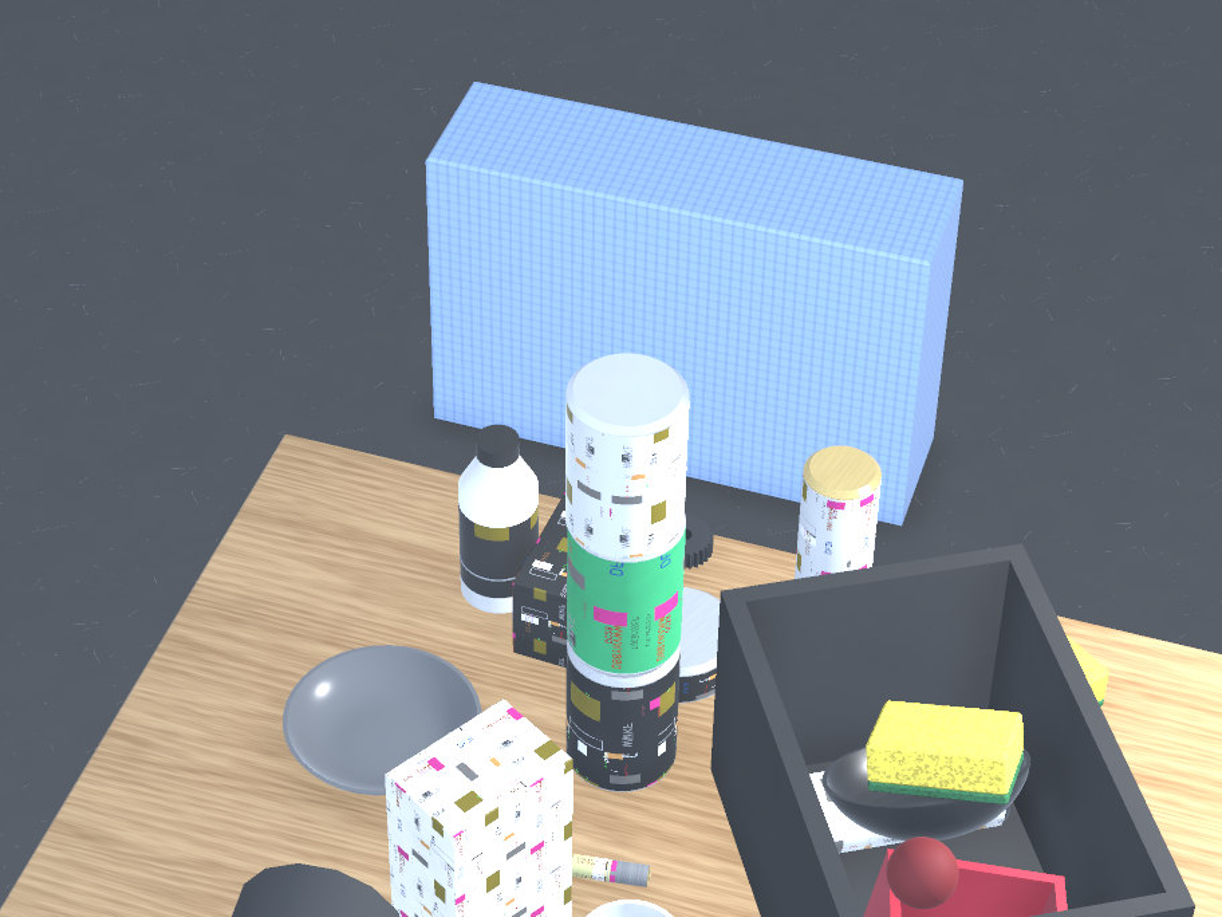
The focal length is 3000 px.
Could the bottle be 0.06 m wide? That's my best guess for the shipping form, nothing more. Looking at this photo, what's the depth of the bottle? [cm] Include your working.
Physical span ~ 5.5 cm
Edge pixels: (458, 519), (537, 519)
Span in pixels = 537 - 458 = 79 px
Depth = focal length * physical span / span in pixels = 3000 * 5.5 / 79 = 208.9 cm
